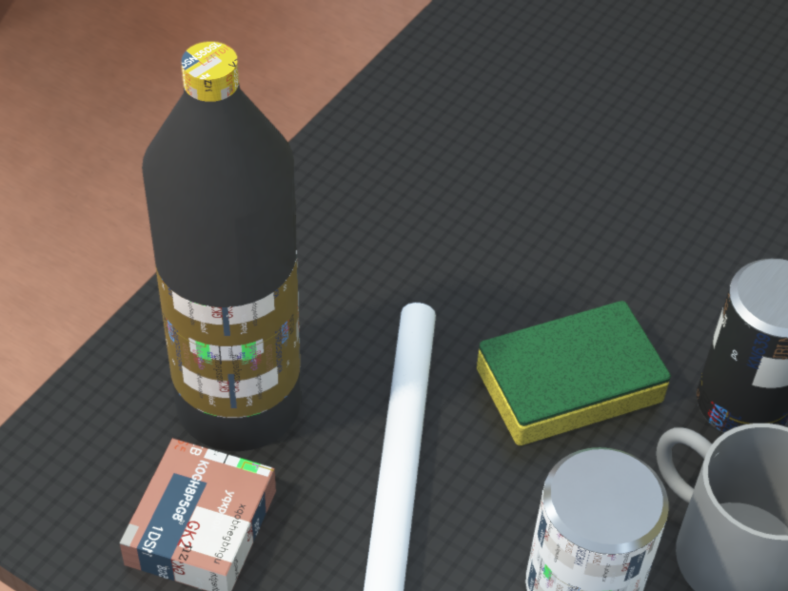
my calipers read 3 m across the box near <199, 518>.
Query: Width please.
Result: That 3 m doesn't fit this picture. I'd estimate 3 inches.
